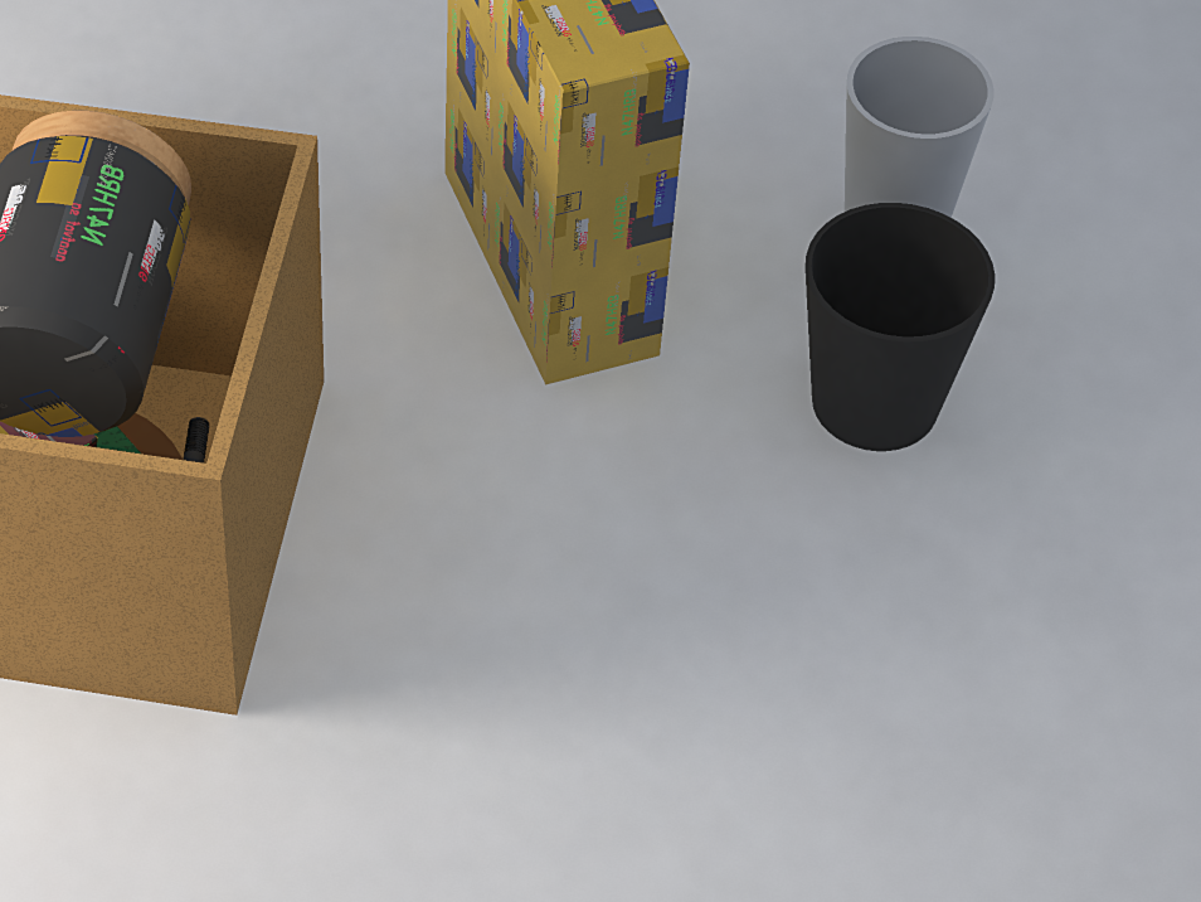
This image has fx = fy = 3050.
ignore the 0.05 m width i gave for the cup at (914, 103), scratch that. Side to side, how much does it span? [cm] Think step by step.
Depth ≈ 145.8 cm
Opposite edges: (846, 121), (982, 129)
Size in the image = √((982 − 846)² + (129 − 121)²) = 136 px
Real size = depth × size in the image / focal length = 145.8 × 136 / 3050 = 6.5 cm
